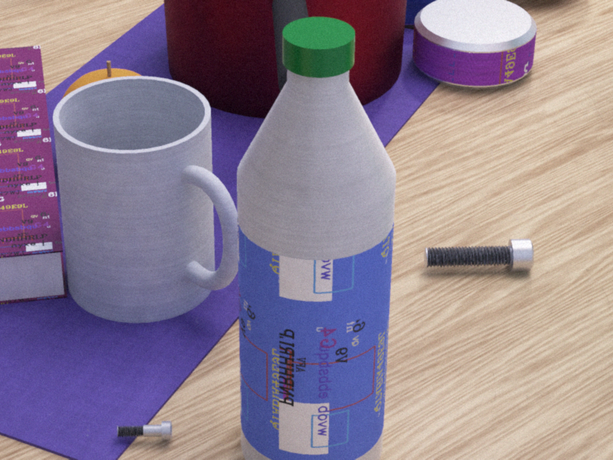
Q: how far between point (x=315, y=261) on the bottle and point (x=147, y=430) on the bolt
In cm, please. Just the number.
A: 15.1
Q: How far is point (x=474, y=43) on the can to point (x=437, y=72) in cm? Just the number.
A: 3.5
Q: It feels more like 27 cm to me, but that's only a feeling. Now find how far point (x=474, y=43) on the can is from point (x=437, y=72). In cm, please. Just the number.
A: 3.5
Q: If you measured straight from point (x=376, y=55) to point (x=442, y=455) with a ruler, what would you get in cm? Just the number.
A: 35.6
